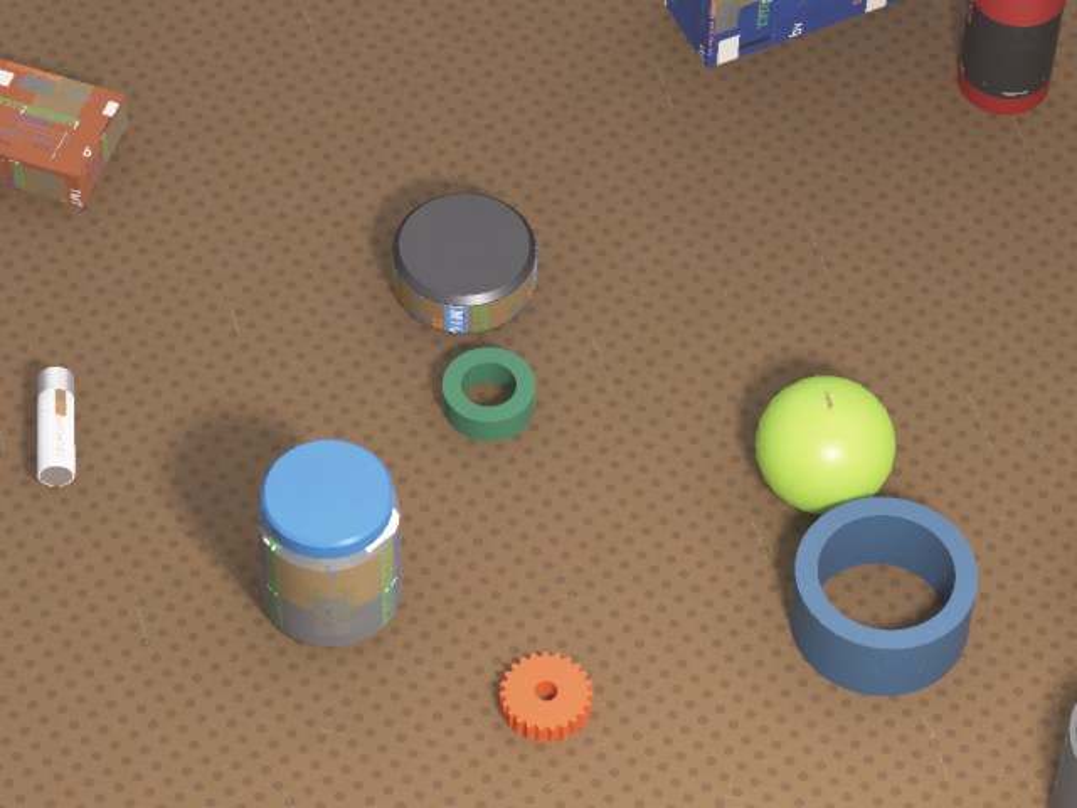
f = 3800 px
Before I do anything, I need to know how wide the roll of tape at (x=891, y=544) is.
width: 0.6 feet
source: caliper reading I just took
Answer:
0.6 feet
